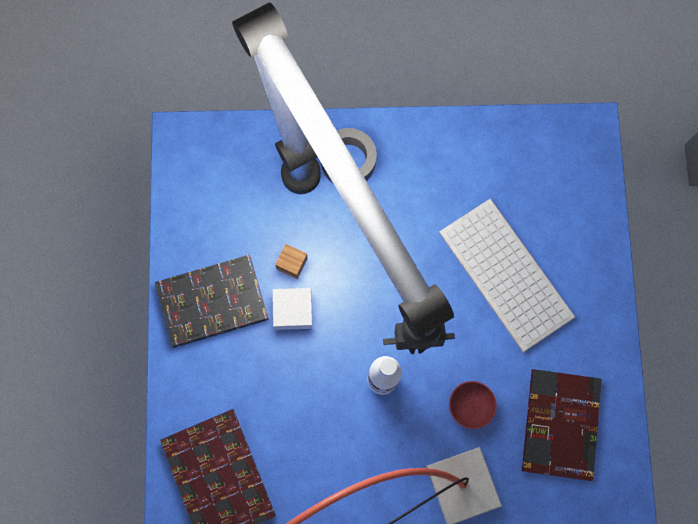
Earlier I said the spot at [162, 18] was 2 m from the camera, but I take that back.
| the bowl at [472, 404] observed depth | 1.93 m |
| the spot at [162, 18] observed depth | 2.91 m |
